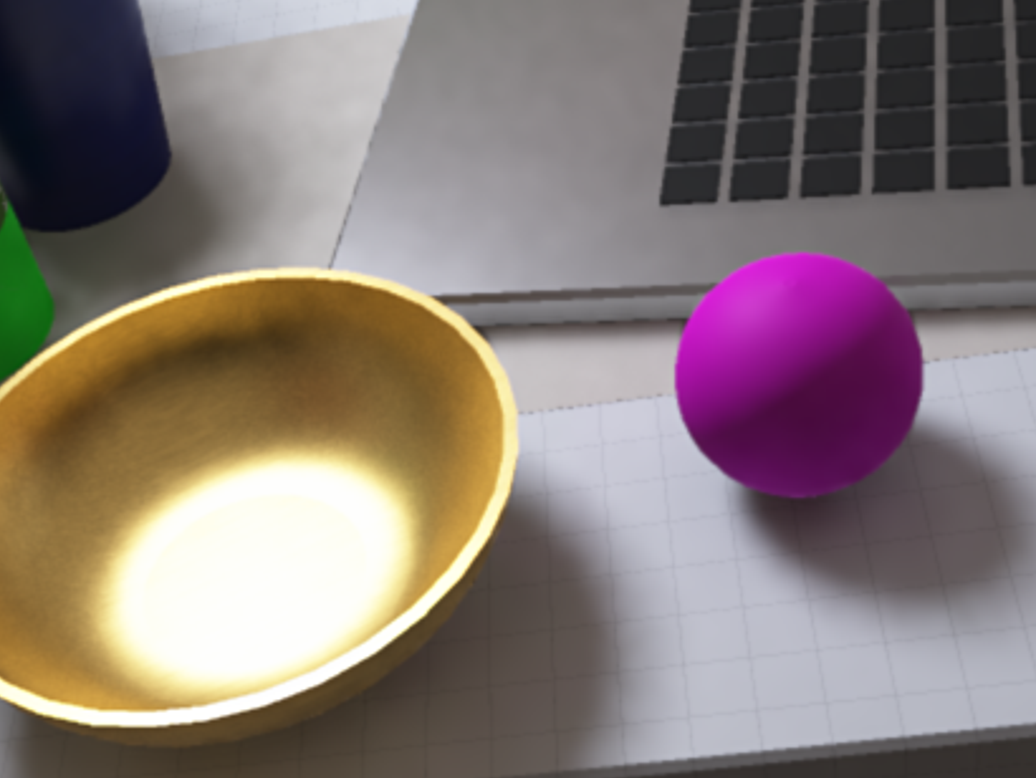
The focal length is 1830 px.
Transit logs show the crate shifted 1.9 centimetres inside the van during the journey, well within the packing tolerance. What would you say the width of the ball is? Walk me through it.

Distance from the camera ~ 41.5 cm
Endpoints: (712, 462), (885, 288)
Size in pixels = sqrt((885 - 712)**2 + (462 - 288)**2) = 245 px
Actual size = distance from the camera * size in pixels / focal length = 41.5 * 245 / 1830 = 5.6 cm
